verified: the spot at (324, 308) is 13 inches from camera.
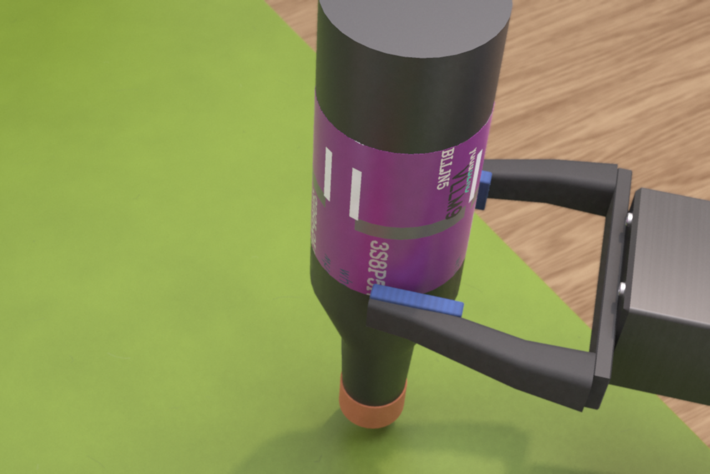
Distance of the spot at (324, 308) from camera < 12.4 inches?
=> No
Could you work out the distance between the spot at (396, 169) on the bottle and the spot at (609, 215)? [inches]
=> 3.3
